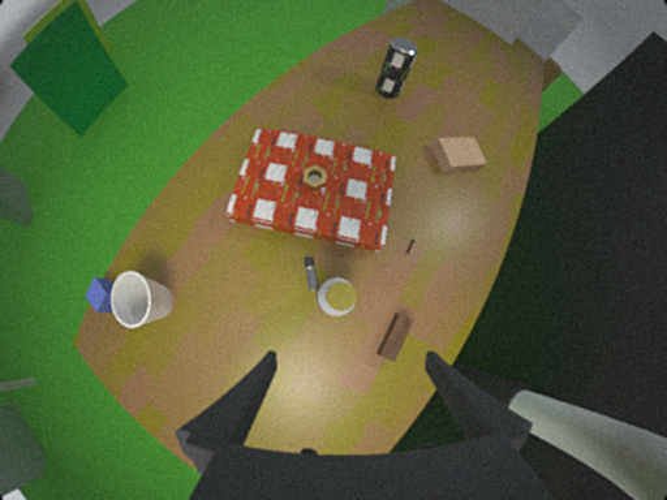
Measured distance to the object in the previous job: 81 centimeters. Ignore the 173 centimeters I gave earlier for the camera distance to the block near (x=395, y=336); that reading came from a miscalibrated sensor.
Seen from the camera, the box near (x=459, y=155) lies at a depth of 42 centimeters.
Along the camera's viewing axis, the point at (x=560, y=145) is 77 centimeters out.
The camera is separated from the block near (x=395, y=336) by 36 centimeters.
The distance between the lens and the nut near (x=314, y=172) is 37 centimeters.
